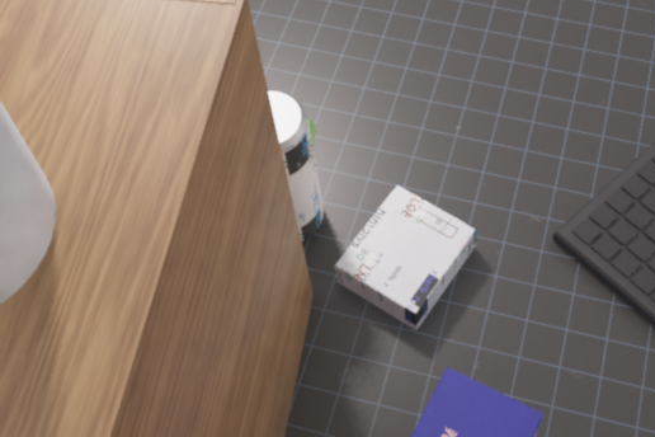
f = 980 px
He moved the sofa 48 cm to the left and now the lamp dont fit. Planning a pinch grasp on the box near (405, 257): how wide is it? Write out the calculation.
Depth ≈ 72.7 cm
Edges: (364, 226), (447, 283)
Size in pixels = √((447 - 364)² + (283 - 226)²) = 101 px
Physical size = depth · size in pixels / focal length = 72.7 · 101 / 980 = 7.5 cm
